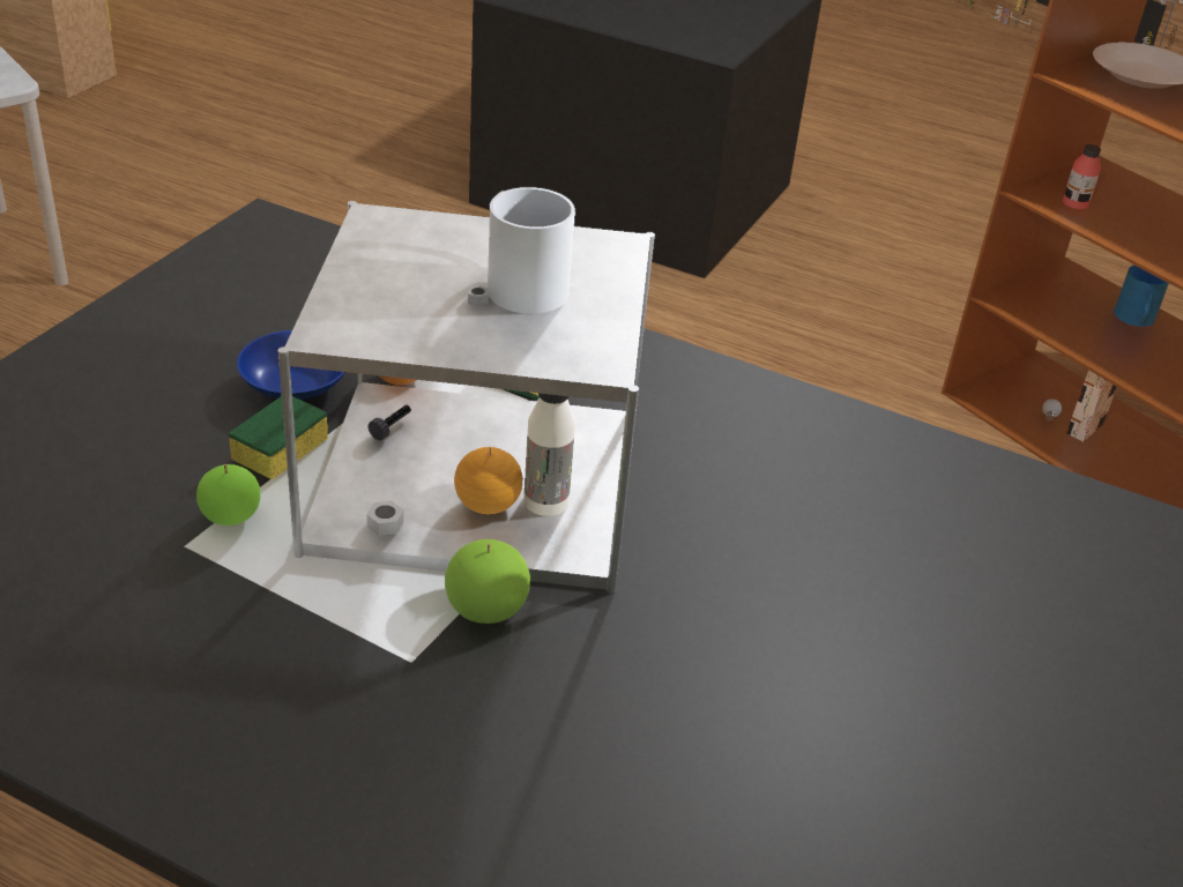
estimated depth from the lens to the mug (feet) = 4.2
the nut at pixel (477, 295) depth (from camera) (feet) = 4.3
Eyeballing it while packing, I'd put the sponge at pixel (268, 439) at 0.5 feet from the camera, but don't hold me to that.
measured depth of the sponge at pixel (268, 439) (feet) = 4.9
